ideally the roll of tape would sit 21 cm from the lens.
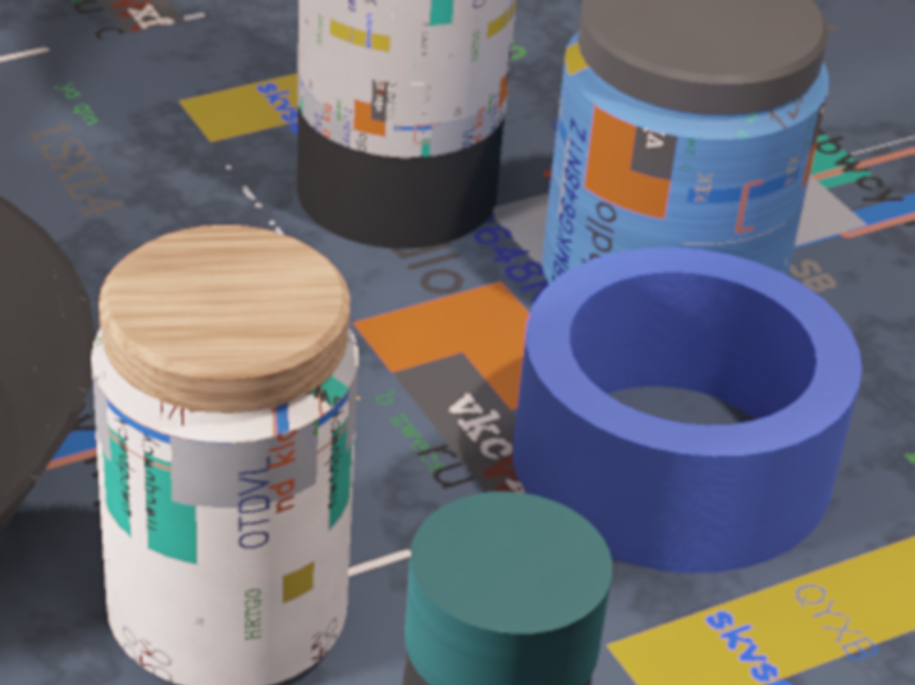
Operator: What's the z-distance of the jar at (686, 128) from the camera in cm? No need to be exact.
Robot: 66
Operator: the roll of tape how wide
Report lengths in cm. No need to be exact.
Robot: 10
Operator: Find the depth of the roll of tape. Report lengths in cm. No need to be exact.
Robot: 69
